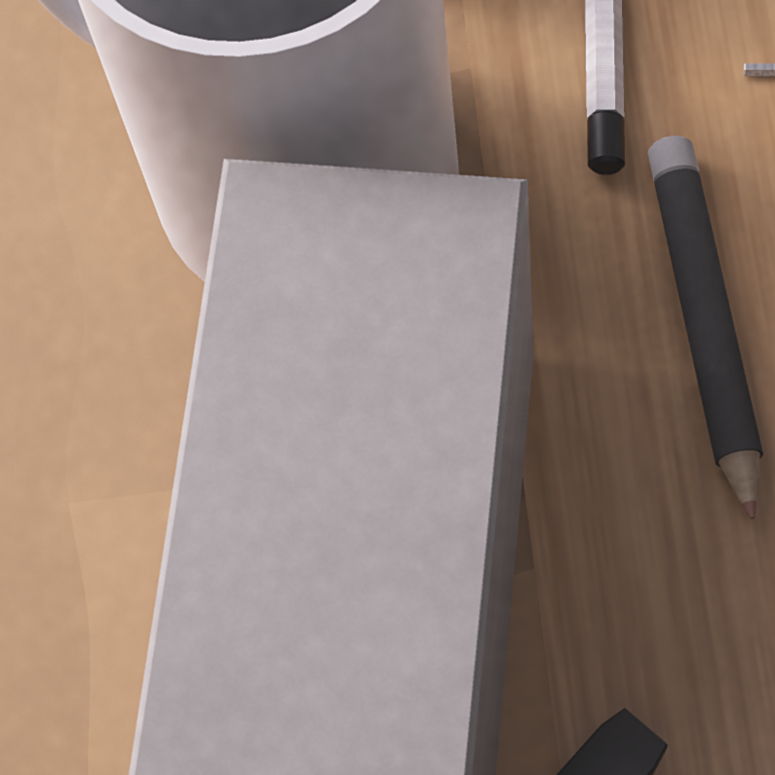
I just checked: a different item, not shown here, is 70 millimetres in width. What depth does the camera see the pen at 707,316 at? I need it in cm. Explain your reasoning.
True size ≈ 1.0 cm
Edges: (687, 332), (732, 322)
Apparent size = sqrt((732 - 687)^2 + (332 - 322)^2) = 46 px
Focal length ≈ 2190 px
Depth = focal length * true size / apparent size = 2190 * 1.0 / 46 = 47.6 cm
